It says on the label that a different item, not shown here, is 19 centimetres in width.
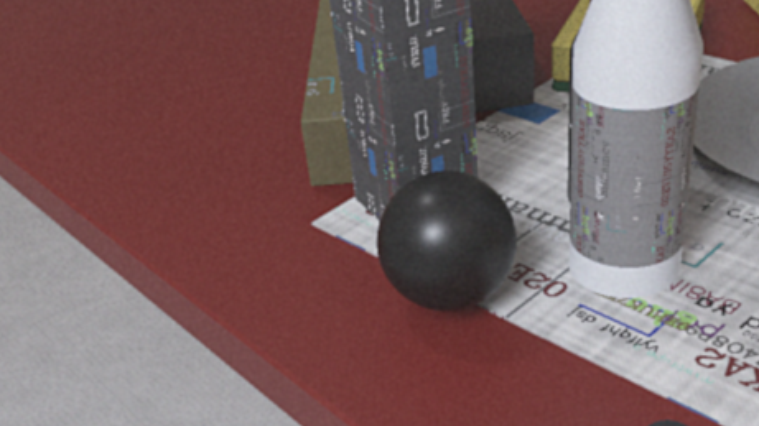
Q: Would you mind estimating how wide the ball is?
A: about 5.5 centimetres
